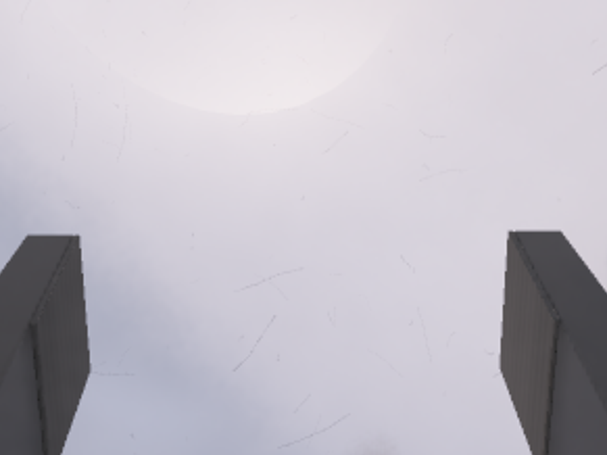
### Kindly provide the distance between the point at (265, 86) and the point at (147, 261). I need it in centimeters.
4.5

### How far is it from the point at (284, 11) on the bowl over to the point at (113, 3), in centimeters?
3.4

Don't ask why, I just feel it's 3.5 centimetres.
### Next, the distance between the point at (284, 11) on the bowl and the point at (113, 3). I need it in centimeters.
3.4

